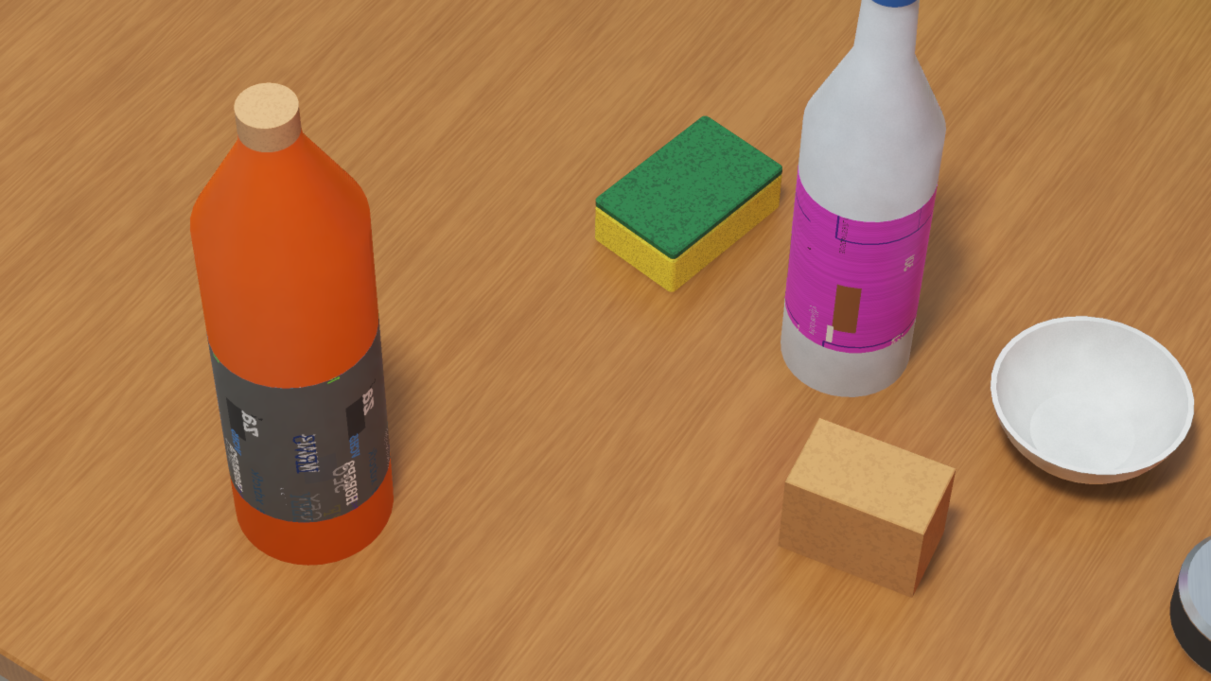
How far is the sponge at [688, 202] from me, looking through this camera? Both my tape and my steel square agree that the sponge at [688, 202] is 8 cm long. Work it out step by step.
True size ≈ 8.0 cm (your figure)
Endpoints: (620, 257), (754, 148)
Size in the image = √((754 − 620)² + (257 − 148)²) = 173 px
Focal length ≈ 2620 px
Distance from the camera = focal length × true size ÷ size in the image = 2620 × 8.0 ÷ 173 = 121.2 cm
